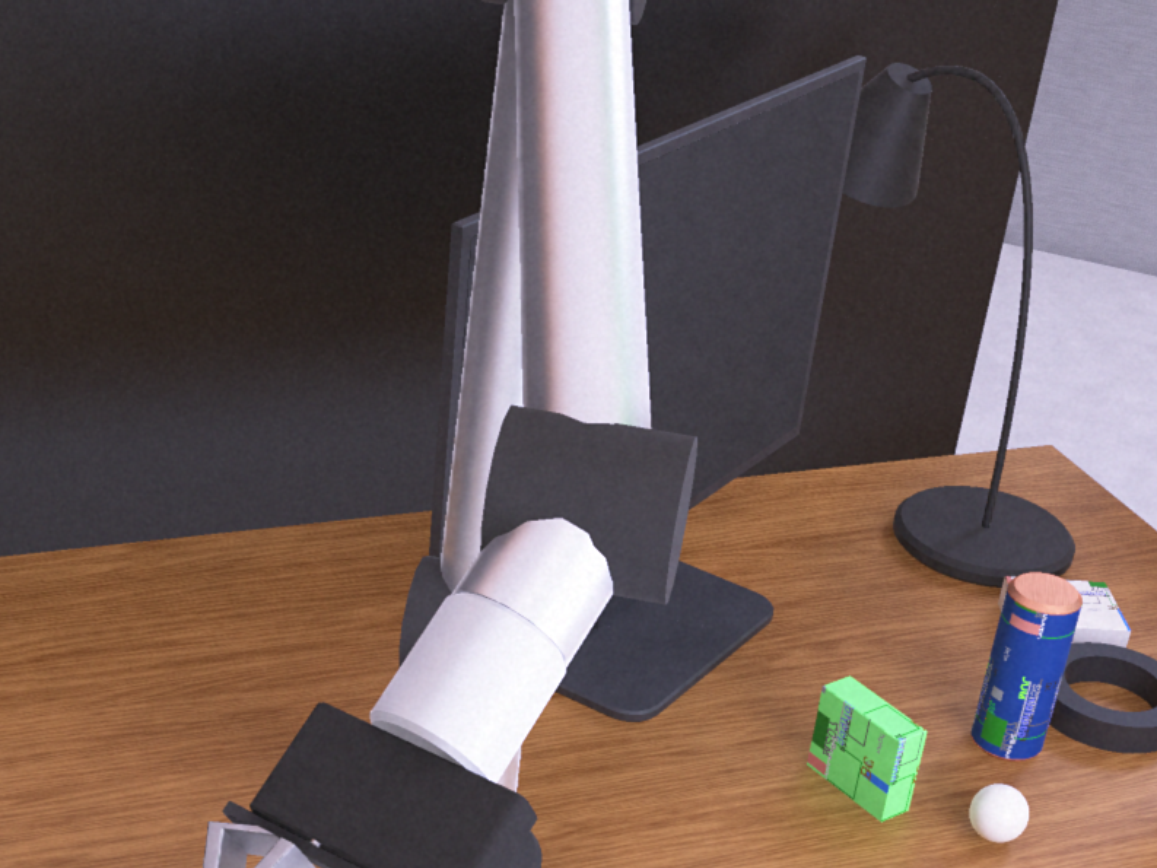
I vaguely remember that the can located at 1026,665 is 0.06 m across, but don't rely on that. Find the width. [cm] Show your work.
Distance ~ 141.4 cm
Opposite edges: (989, 657), (1061, 676)
Apparent span = sqrt((1061 - 989)**2 + (676 - 657)**2) = 74 px
Focal length ~ 1990 px
Actual span = distance * apparent span / focal length = 141.4 * 74 / 1990 = 5.3 cm
